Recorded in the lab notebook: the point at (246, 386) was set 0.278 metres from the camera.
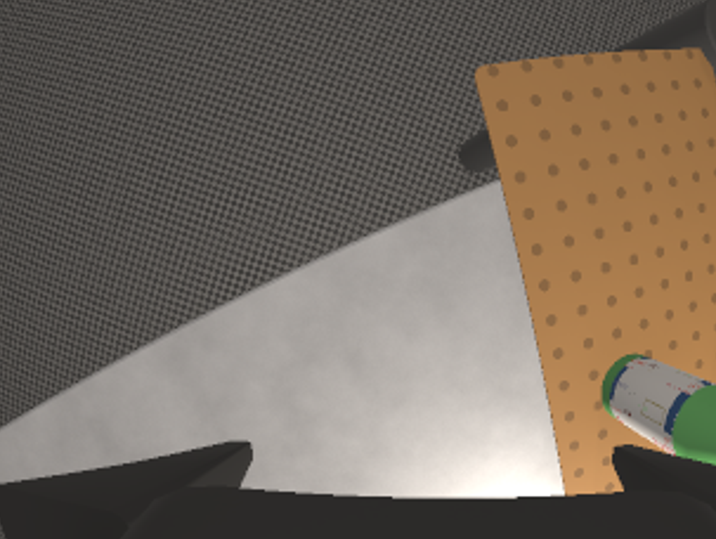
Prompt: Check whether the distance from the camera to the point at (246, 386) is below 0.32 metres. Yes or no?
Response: Yes.

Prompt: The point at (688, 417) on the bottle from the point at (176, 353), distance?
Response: 0.271 metres.

